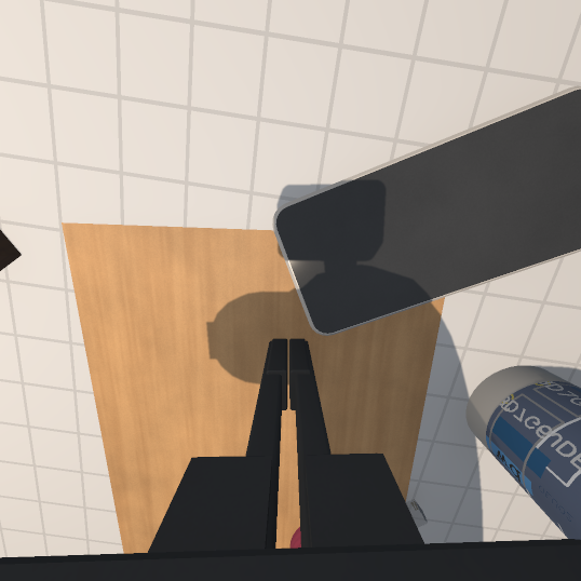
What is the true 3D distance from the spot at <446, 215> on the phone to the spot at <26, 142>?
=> Approx. 206 millimetres
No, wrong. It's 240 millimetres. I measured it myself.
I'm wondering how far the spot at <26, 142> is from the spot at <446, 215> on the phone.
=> 240 millimetres
